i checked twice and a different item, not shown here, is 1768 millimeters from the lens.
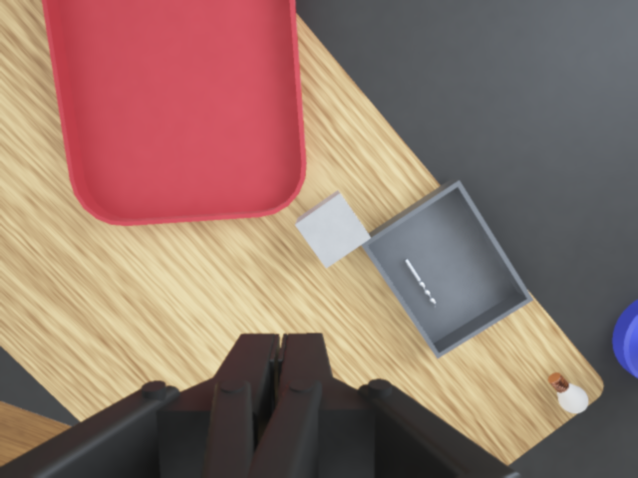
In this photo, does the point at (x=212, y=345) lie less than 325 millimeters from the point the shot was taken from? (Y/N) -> N.
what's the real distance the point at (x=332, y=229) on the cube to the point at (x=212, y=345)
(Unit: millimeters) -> 174 millimeters.
